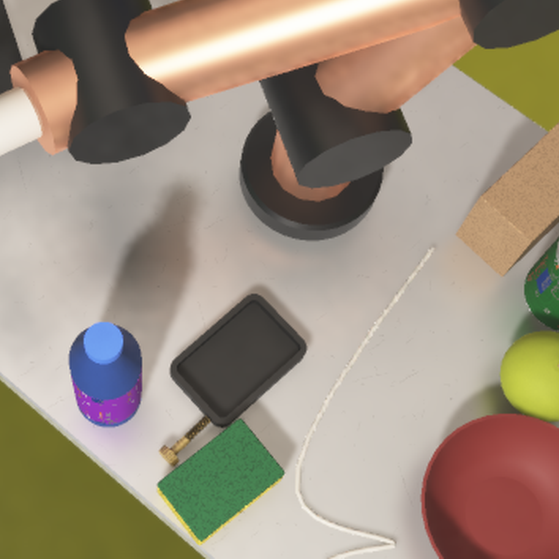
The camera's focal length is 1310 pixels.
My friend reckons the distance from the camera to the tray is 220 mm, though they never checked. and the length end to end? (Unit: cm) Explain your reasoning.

Depth ~ 116.8 cm
Edge pixels: (192, 400), (282, 319)
Apparent size = sqrt((282 - 192)**2 + (400 - 319)**2) = 121 px
Actual size = depth * apparent size / focal length = 116.8 * 121 / 1310 = 10.8 cm
